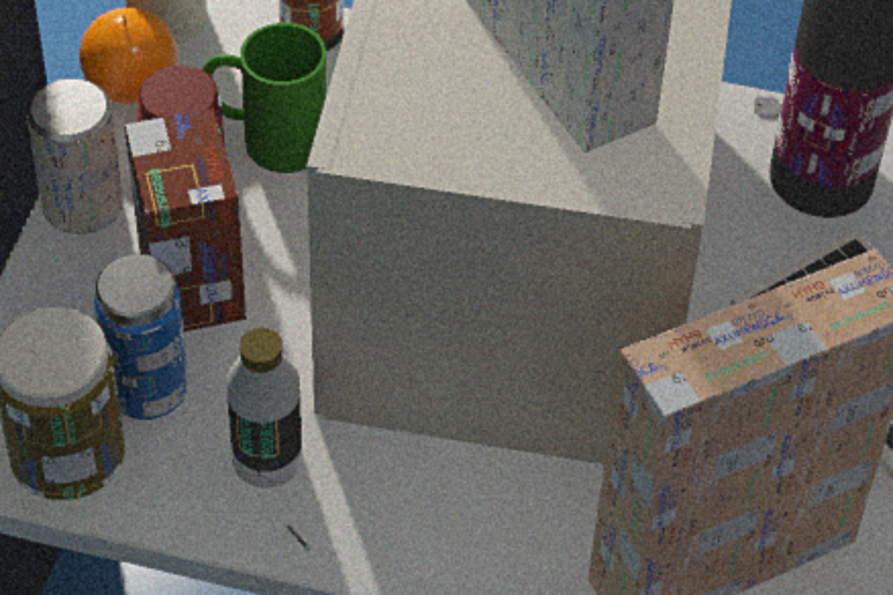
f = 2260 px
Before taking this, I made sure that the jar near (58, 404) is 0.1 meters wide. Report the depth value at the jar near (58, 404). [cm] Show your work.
Real size ~ 10.0 cm (from the question)
Endpoints: (1, 415), (117, 391)
Apparent size = sqrt((117 - 1)**2 + (415 - 391)**2) = 118 px
Depth = focal length * real size / apparent size = 2260 * 10.0 / 118 = 191.5 cm
